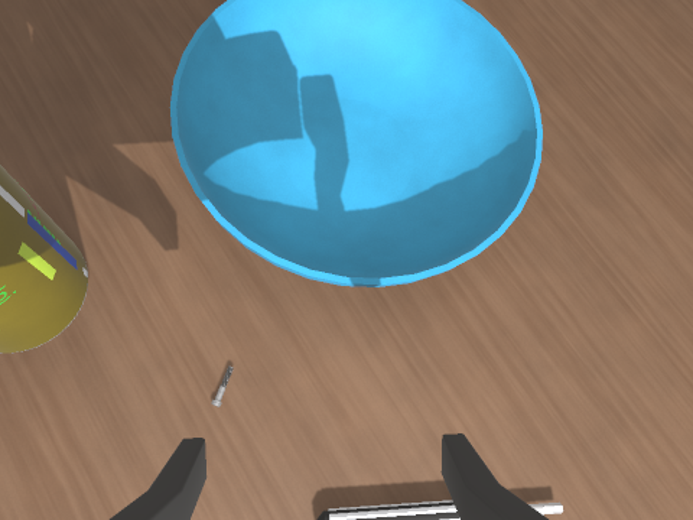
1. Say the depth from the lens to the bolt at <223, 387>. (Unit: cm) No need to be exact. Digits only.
26
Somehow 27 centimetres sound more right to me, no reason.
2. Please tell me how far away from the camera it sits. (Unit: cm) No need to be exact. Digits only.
26
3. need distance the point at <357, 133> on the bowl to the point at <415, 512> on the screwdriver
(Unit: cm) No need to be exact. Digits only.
20
